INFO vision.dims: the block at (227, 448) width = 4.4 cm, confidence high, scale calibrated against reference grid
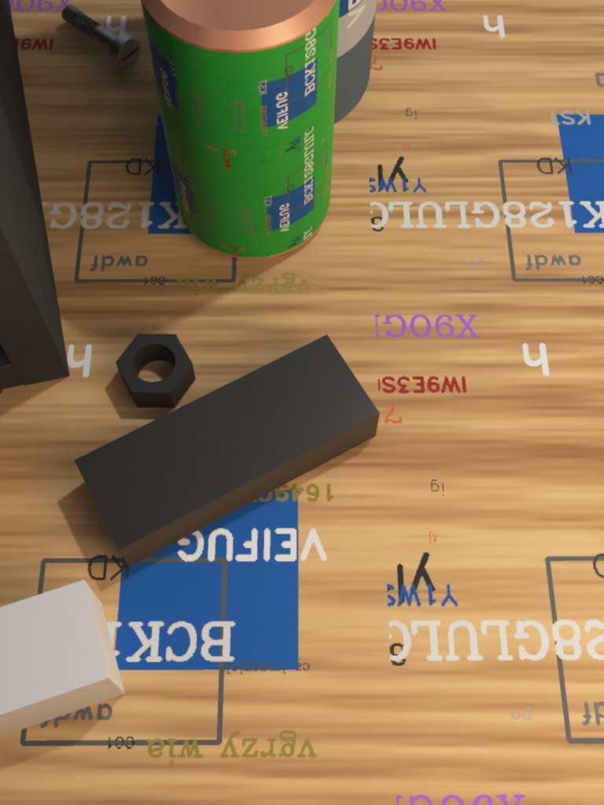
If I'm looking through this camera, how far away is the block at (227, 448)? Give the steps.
Actual size = 4.4 cm (your figure)
Edges: (206, 395), (257, 497)
Size in pixels = √((257 - 206)² + (497 - 395)²) = 114 px
Focal length ≈ 960 px
Depth = focal length × actual size / size in pixels = 960 × 4.4 / 114 = 37.1 cm
